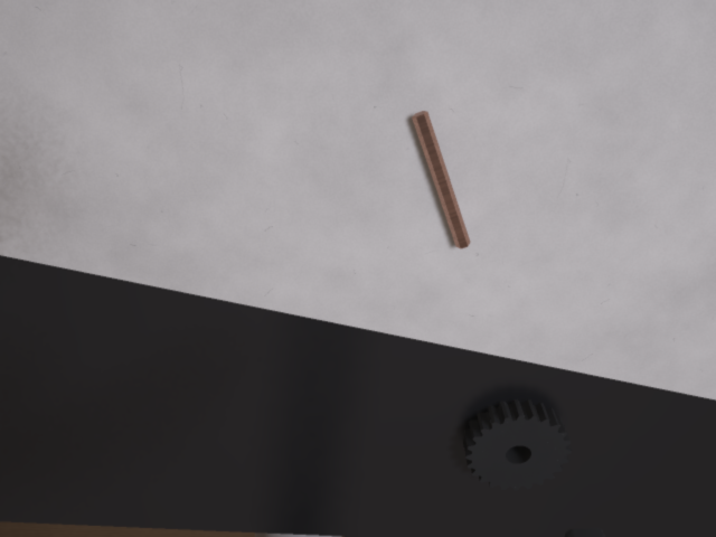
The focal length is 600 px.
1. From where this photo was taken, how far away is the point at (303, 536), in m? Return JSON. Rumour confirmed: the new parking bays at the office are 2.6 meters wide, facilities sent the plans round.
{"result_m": 0.574}
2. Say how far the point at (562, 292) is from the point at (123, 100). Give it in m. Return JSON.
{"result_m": 0.222}
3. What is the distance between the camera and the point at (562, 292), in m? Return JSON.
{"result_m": 0.297}
